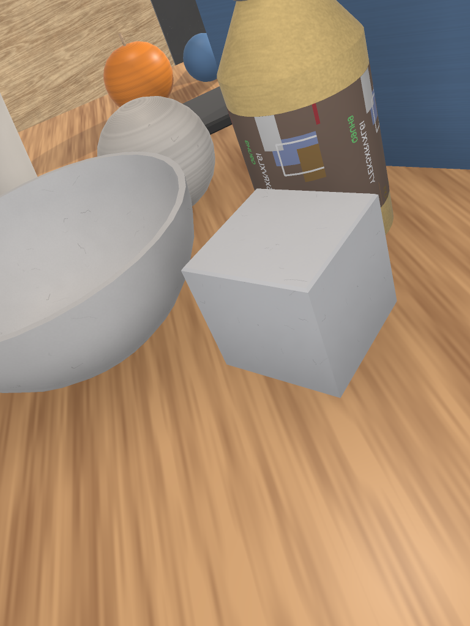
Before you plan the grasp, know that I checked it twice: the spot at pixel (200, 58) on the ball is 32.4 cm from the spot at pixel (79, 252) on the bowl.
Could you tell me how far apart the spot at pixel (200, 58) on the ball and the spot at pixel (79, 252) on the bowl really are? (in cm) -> 32.4 cm
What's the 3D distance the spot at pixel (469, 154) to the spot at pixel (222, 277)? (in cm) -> About 19.2 cm
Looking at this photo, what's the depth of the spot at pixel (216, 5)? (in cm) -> About 35.3 cm
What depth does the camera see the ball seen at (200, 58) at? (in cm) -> About 58 cm
